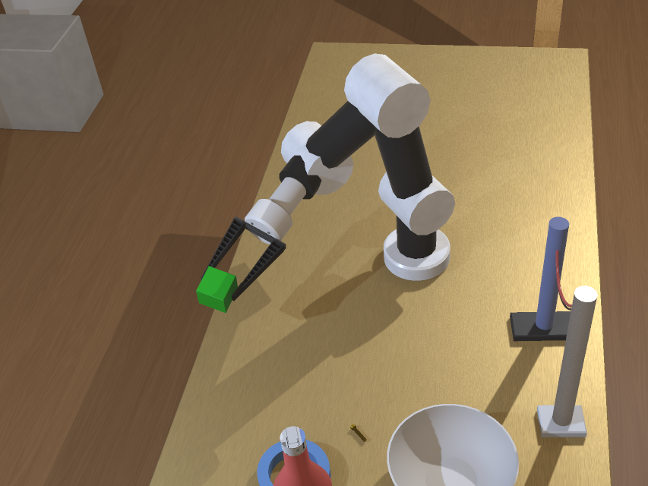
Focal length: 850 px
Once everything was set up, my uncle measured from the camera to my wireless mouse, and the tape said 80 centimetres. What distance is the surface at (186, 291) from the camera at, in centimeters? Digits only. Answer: 247
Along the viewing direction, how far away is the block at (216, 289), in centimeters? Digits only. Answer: 138
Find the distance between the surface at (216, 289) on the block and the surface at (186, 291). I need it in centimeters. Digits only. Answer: 111
